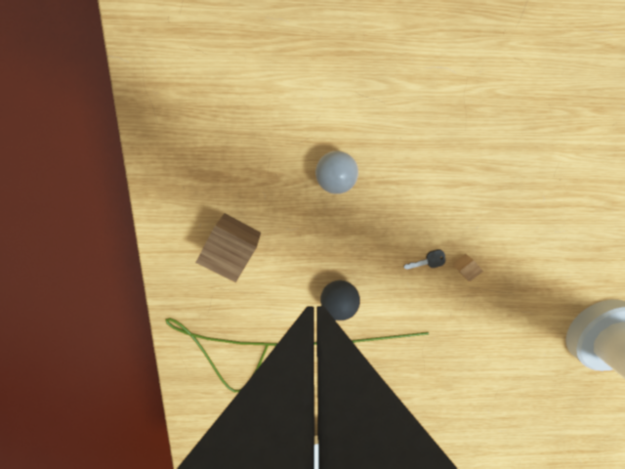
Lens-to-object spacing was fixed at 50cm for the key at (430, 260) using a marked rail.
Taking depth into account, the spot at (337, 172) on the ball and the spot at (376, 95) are 11.6cm apart.
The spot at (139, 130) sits 42.5cm from the camera.
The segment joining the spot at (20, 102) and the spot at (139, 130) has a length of 144.7cm.
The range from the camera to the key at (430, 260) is 50cm.
